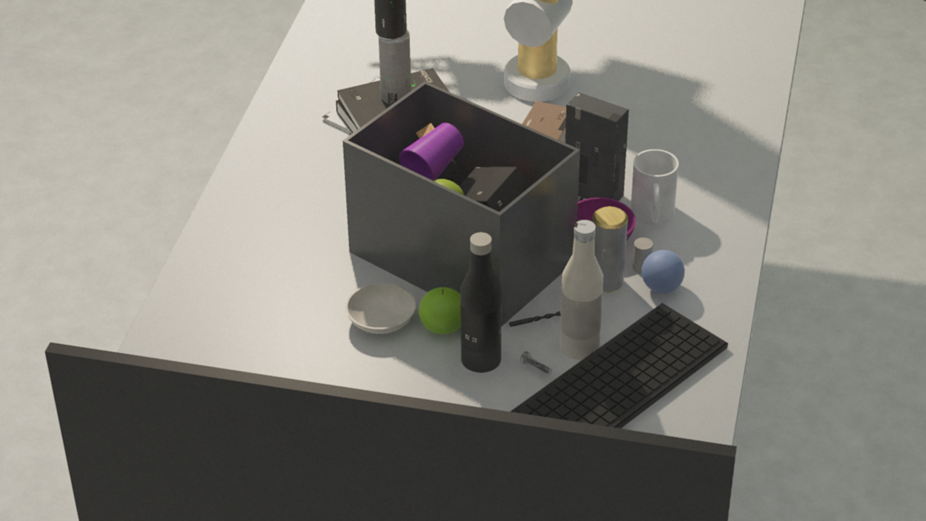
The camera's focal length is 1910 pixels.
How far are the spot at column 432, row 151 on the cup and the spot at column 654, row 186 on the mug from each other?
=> It comes to 1.2 feet.
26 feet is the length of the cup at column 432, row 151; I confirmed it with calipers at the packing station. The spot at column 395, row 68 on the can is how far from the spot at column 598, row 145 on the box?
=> Just about 1.3 feet.
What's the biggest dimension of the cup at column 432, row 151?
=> That 26 feet doesn't fit this picture. I'd estimate 0.3 feet.
